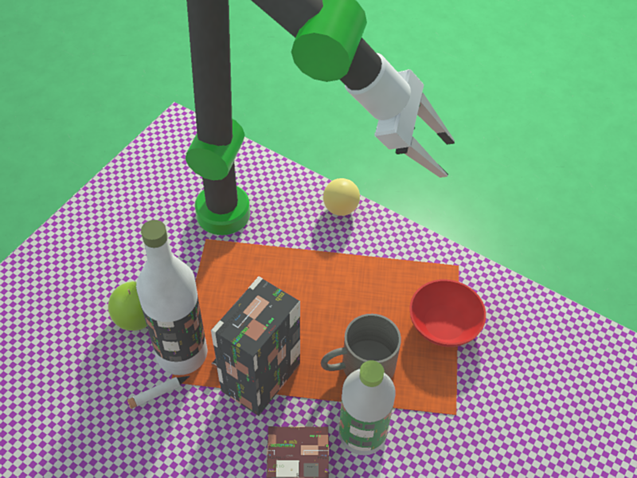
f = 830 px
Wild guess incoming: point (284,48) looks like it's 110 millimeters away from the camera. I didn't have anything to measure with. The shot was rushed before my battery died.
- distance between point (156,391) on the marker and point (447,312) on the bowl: 454 millimeters
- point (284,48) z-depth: 2997 millimeters
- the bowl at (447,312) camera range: 1285 millimeters
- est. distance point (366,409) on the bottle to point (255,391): 162 millimeters
